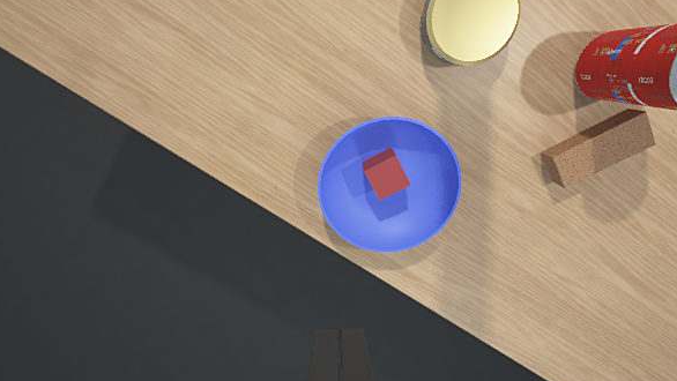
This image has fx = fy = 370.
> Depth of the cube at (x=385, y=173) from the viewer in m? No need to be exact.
0.38 m
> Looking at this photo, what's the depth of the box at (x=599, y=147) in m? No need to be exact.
0.39 m
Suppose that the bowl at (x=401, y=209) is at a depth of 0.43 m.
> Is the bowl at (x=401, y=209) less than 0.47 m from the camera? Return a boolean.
true
